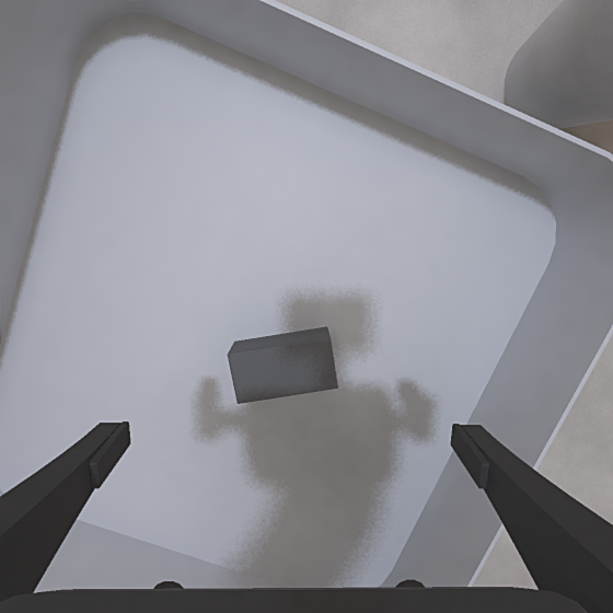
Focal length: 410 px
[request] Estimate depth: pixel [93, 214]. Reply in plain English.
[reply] The camera depth at pixel [93, 214] is 23.5 centimeters.
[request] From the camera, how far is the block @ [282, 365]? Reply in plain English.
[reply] Measured from the camera, the block @ [282, 365] is 22.6 centimeters away.
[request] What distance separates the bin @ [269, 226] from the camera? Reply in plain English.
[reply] The bin @ [269, 226] is at a depth of 23.8 centimeters.
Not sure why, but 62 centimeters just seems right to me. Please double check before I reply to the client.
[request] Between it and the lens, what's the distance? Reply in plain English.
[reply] The bin @ [269, 226] has a depth from the camera of 23.8 centimeters.
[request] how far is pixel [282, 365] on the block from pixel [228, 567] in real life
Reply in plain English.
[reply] The direct distance between pixel [282, 365] on the block and pixel [228, 567] works out to 16.3 centimeters.
